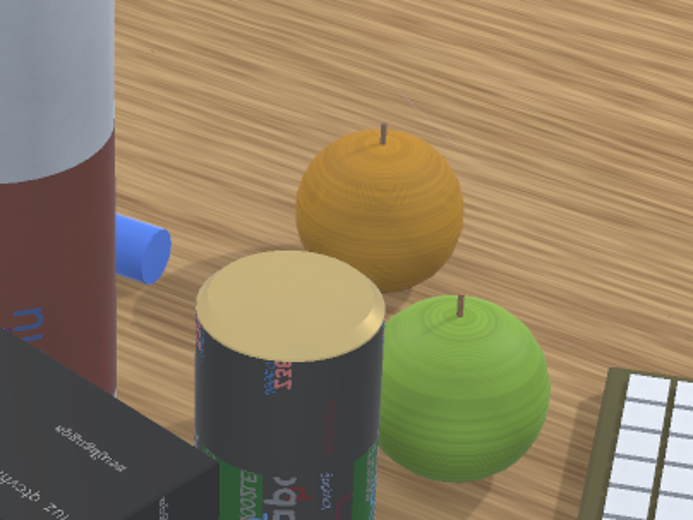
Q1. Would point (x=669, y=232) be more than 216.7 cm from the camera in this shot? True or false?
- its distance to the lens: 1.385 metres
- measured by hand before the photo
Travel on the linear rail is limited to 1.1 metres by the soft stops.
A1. False.

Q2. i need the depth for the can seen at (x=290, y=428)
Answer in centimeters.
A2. Approximately 105.8 cm.

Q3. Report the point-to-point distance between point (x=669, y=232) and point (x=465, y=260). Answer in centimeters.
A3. Approximately 11.1 cm.

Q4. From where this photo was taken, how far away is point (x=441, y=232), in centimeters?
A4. Approximately 129.3 cm.

